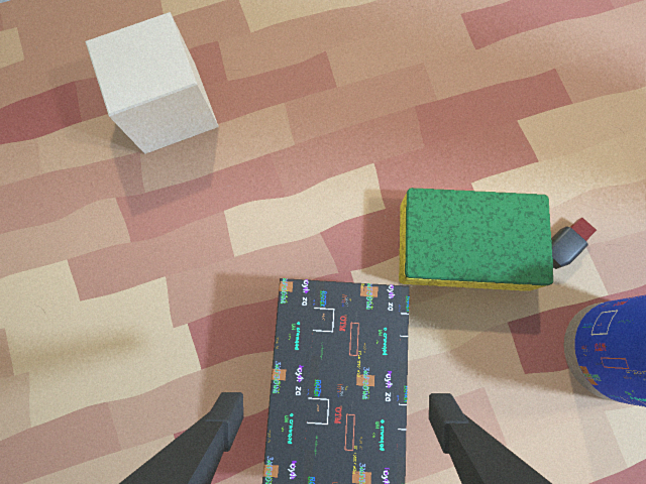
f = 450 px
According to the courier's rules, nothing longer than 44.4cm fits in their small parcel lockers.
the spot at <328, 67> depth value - 37.8cm
